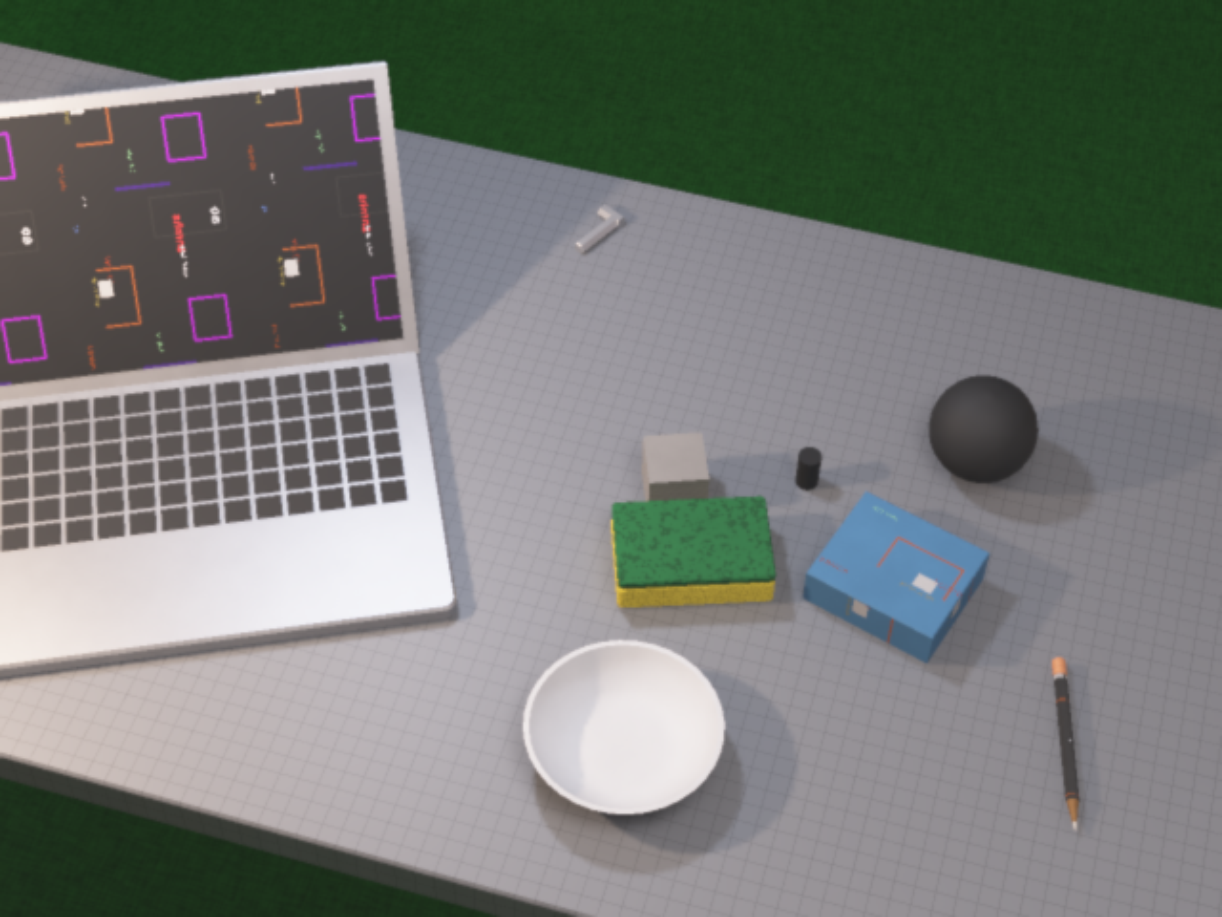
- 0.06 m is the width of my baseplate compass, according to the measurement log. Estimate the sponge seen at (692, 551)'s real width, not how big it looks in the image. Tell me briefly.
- About 0.06 m.
